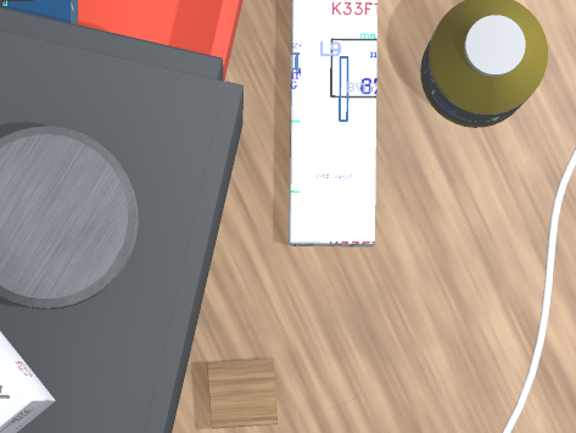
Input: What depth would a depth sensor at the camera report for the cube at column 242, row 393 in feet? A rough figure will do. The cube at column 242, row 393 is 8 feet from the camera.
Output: 8 feet
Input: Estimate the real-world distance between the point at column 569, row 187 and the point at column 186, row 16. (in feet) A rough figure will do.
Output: ~1 foot
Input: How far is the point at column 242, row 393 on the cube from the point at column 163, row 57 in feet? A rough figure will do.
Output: ~1 foot
